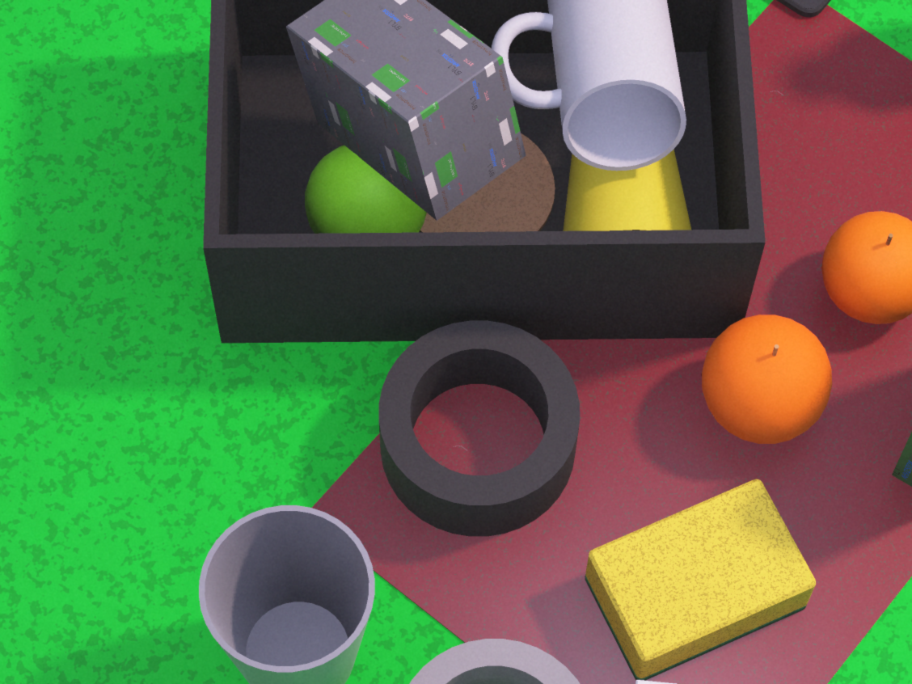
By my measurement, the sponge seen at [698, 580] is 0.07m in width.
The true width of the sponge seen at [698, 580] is 0.07m.
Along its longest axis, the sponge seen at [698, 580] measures 0.1m.
